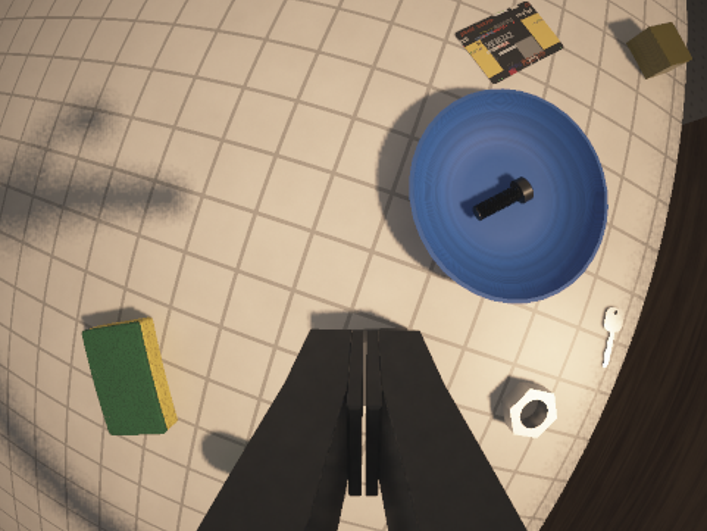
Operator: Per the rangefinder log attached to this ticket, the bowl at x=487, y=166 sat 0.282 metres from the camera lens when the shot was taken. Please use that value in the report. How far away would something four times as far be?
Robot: 1.128 metres
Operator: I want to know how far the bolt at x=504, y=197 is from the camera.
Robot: 0.269 metres
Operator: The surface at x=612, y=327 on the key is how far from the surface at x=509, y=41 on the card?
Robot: 0.253 metres
